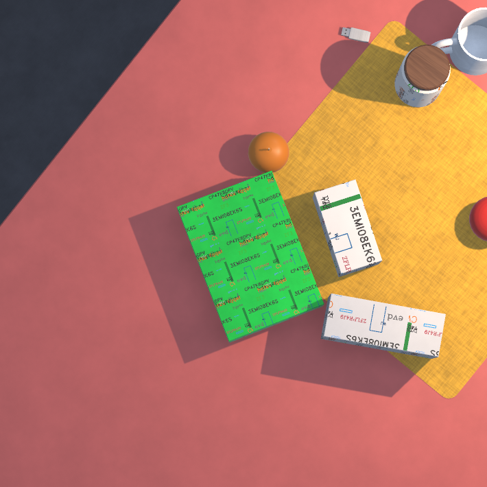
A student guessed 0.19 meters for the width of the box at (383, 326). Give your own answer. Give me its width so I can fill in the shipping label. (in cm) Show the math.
Distance from the camera ≈ 253.4 cm
Edges: (379, 348), (387, 303)
Apparent size = √((387 − 379)² + (348 − 303)²) = 46 px
Focal length ≈ 1790 px
Real size = distance from the camera × apparent size ÷ focal length = 253.4 × 46 ÷ 1790 = 6.5 cm
